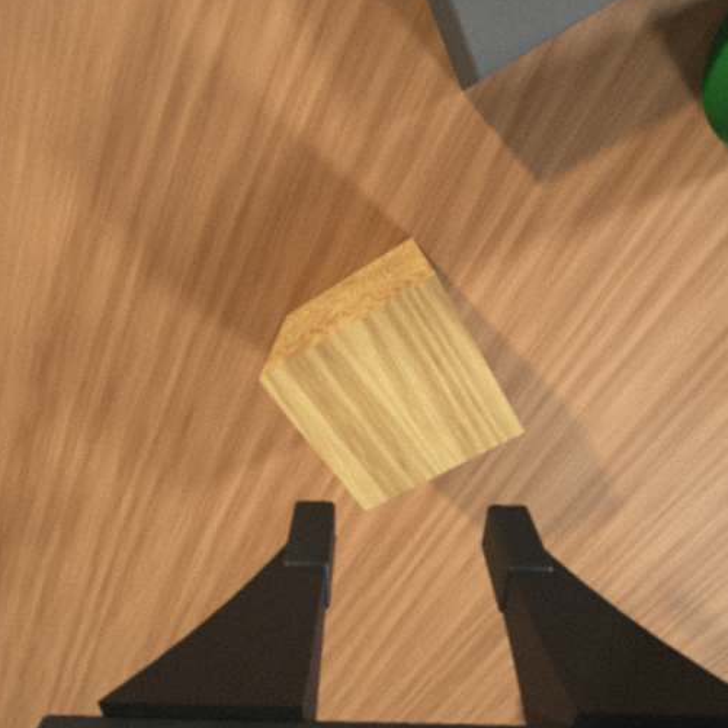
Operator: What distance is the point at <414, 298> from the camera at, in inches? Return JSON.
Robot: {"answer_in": 5}
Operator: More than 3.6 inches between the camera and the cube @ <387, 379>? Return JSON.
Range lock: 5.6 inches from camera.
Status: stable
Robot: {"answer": true}
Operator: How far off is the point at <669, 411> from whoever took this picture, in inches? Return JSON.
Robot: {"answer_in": 8.7}
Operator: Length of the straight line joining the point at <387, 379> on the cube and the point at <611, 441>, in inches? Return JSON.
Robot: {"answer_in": 5.9}
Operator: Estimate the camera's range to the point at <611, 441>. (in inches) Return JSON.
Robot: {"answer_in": 9}
